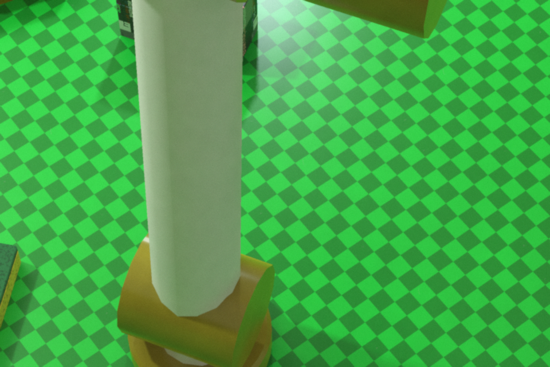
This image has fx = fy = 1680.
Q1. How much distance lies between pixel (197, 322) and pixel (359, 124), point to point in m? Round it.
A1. 0.4 m

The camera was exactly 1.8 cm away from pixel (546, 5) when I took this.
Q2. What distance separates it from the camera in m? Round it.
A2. About 1.8 m, going by the photo. Is 1.8 cm a typo?

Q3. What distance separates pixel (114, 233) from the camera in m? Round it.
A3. 1.7 m

